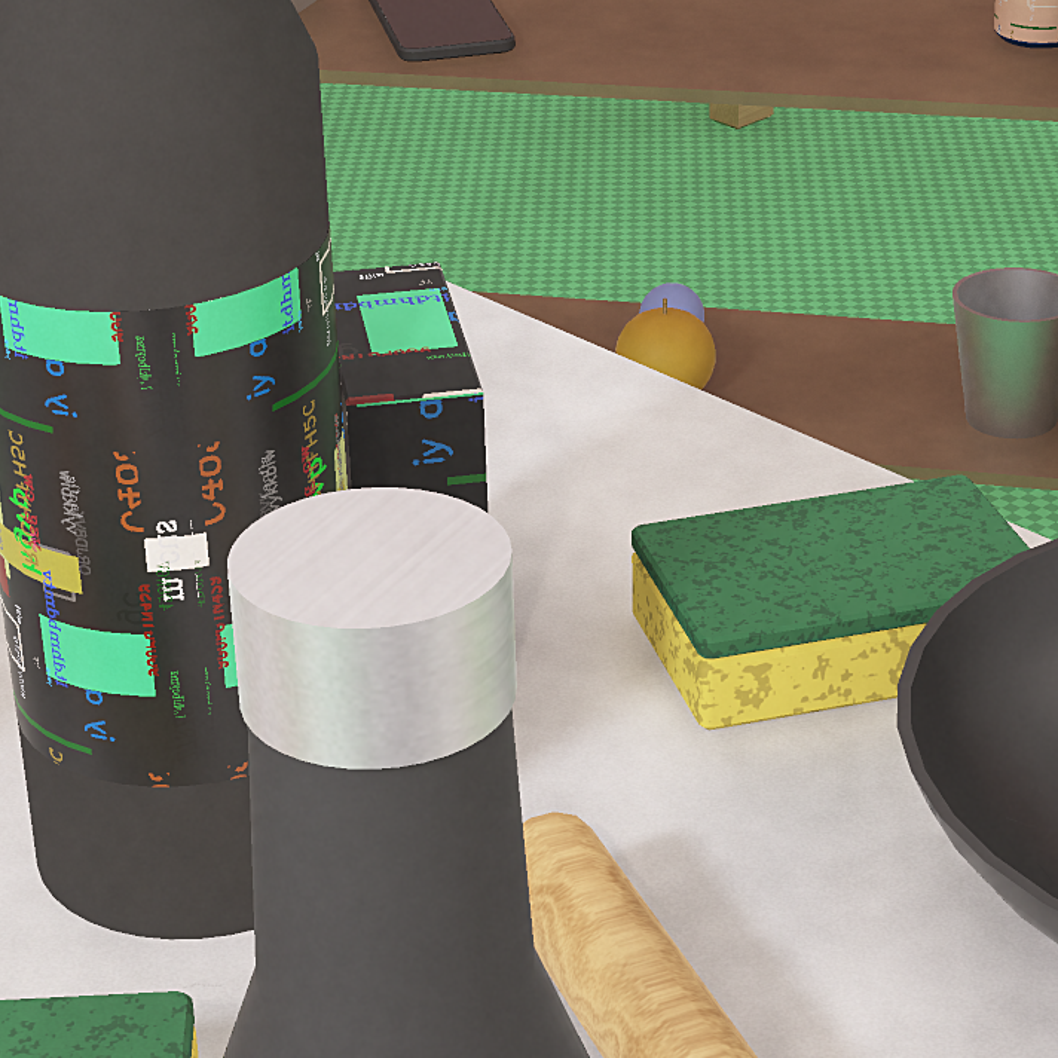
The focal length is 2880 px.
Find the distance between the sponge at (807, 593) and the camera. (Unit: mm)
About 694 millimeters from the camera.
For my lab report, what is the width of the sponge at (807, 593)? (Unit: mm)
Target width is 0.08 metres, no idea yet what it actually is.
It's about 82 millimeters across.
